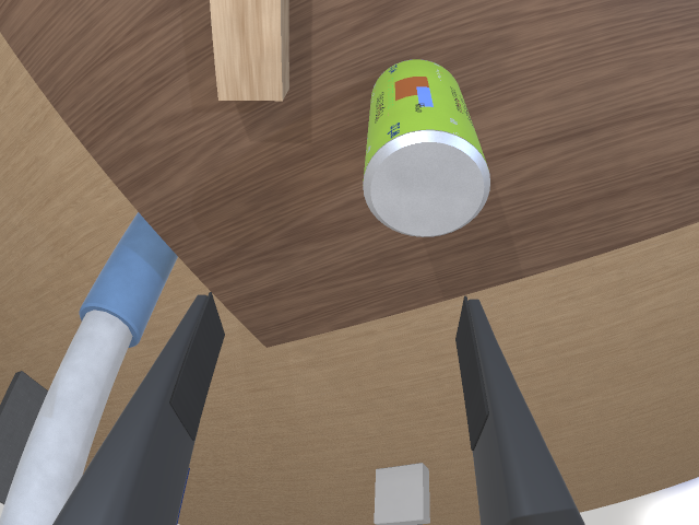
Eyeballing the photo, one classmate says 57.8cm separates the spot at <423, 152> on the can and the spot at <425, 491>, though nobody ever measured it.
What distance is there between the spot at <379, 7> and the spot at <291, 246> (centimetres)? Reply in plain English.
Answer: Straight-line distance, the spot at <379, 7> to the spot at <291, 246>: 23.1 cm.
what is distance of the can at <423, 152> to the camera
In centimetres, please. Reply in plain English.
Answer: Seen from the camera, the can at <423, 152> lies at a depth of 20.5 cm.
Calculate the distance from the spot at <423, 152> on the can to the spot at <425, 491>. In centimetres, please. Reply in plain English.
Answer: From the spot at <423, 152> on the can to the spot at <425, 491> it is 251.8 cm.
